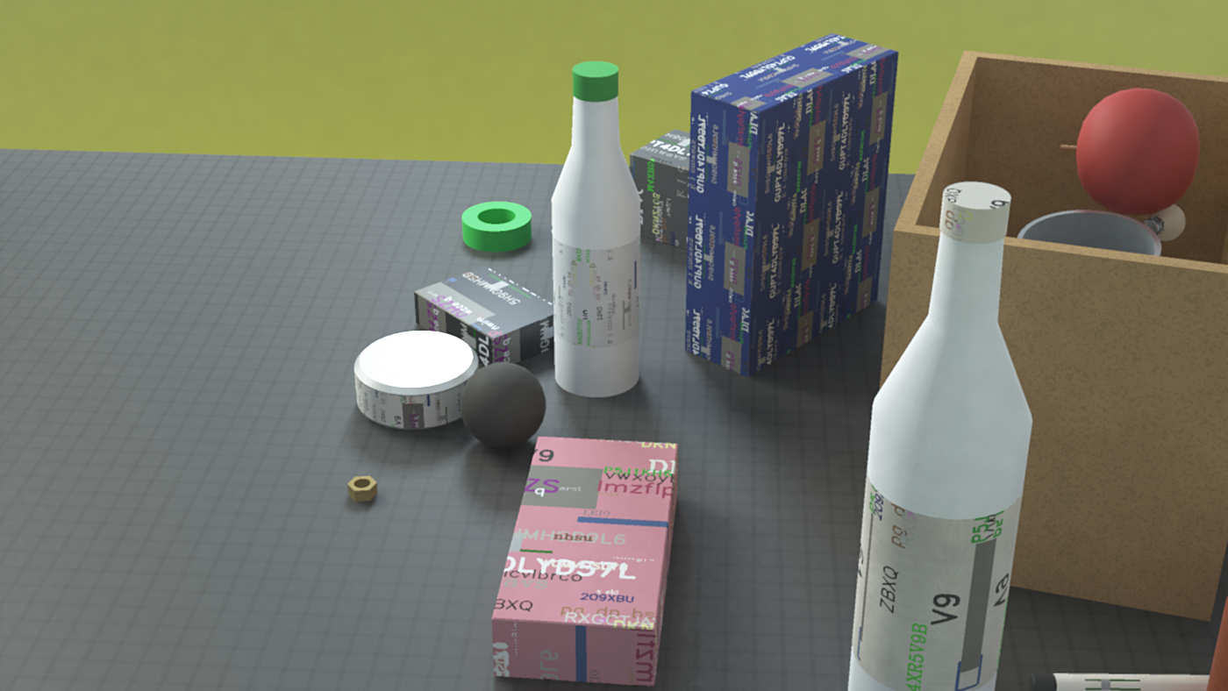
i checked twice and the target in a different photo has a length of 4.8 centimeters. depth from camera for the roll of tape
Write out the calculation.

Physical span: about 5.6 cm
Opposite edges: (462, 226), (531, 226)
Apparent span = 531 - 462 = 69 px
Focal length: about 1710 px
Distance from the camera = focal length * physical span / apparent span = 1710 * 5.6 / 69 = 138.8 cm
